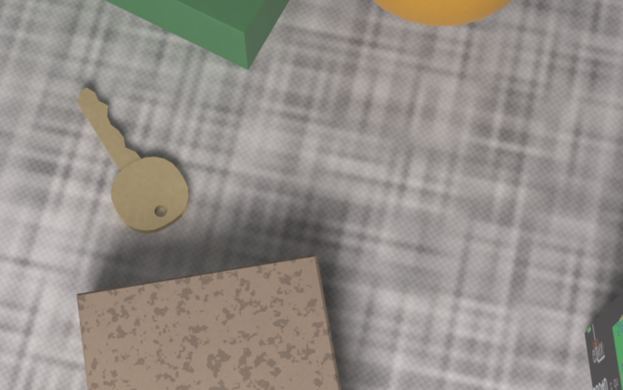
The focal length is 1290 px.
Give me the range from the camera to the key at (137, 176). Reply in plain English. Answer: 40.9 cm.
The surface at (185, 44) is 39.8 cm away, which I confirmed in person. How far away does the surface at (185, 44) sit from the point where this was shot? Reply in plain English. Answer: That's 39.8 cm.
